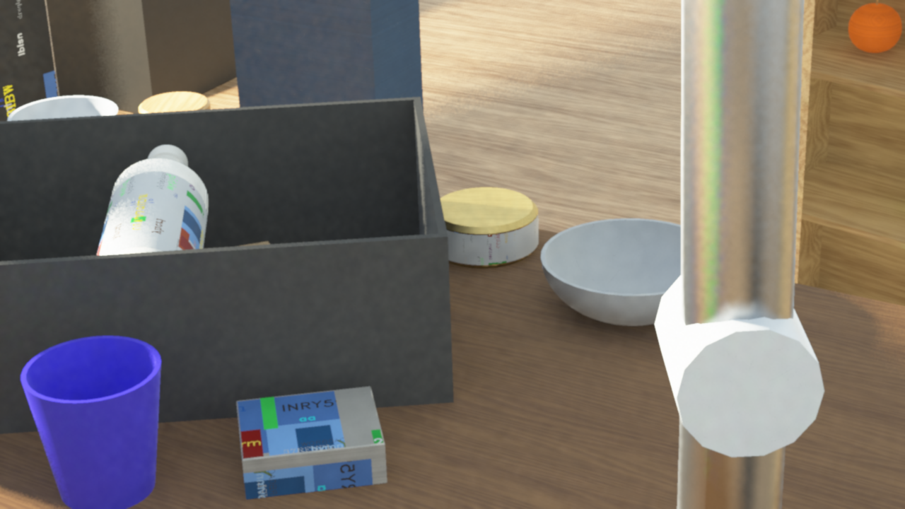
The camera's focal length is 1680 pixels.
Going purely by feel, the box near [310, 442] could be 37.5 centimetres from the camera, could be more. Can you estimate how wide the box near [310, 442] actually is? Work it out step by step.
Distance from the camera ≈ 100.9 cm
Edge pixels: (241, 450), (381, 434)
Span in the image = √((381 - 241)² + (450 - 434)²) = 141 px
Actual span = distance from the camera × span in the image / focal length = 100.9 × 141 / 1680 = 8.5 cm
